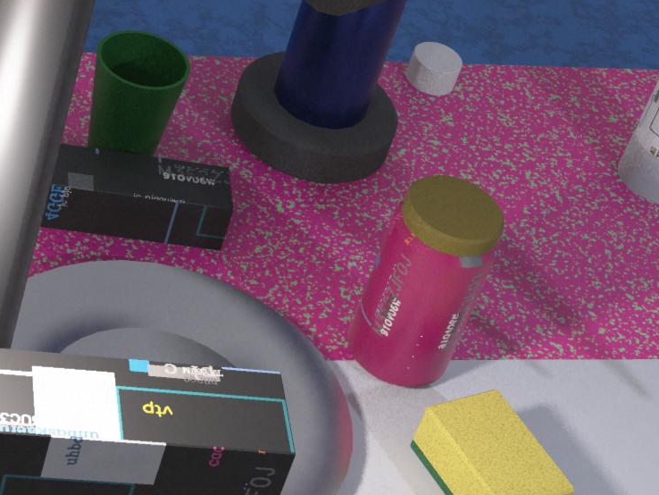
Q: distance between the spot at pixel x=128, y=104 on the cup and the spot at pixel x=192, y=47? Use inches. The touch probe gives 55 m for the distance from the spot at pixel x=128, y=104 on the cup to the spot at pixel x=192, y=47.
55 m can't be right. It looks like about 55 inches.
